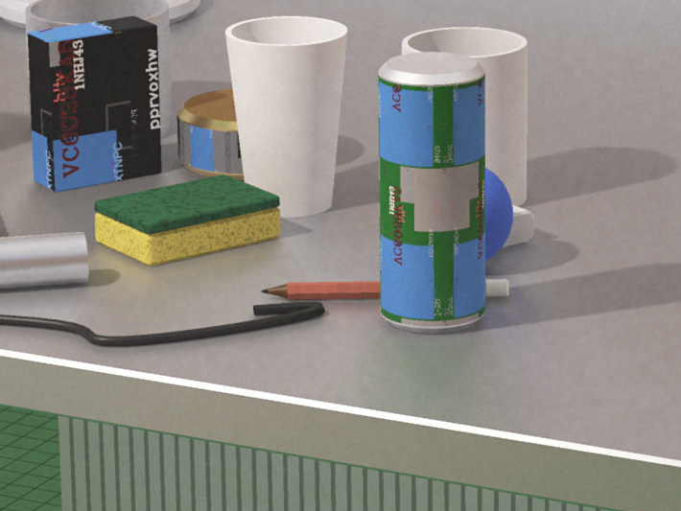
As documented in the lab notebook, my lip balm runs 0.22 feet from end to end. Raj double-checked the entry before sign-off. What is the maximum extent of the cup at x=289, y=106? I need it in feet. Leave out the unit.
0.4
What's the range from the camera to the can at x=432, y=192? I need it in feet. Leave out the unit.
5.6
